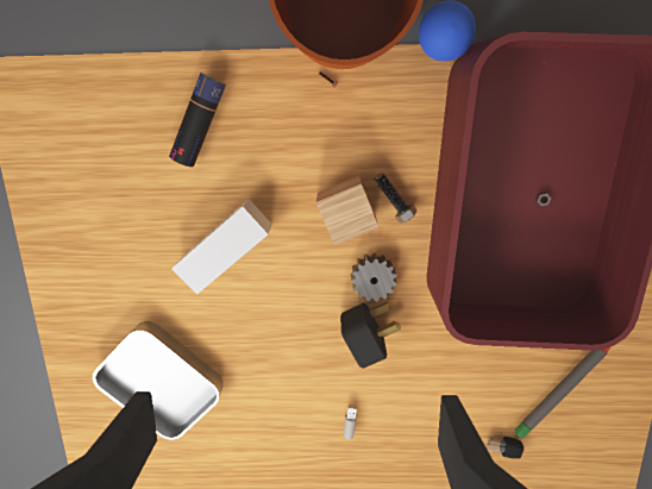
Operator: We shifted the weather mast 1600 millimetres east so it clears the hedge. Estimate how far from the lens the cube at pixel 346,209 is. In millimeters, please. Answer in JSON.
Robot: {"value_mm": 395}
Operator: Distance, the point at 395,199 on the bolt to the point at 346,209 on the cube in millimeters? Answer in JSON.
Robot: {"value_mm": 48}
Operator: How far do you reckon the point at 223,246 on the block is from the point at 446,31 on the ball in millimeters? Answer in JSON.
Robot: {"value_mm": 229}
